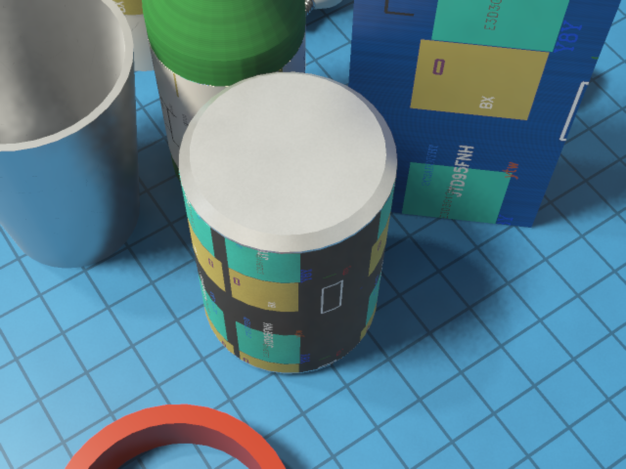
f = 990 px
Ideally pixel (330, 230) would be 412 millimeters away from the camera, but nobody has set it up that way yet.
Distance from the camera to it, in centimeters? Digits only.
31.9

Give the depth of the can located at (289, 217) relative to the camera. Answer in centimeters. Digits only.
32

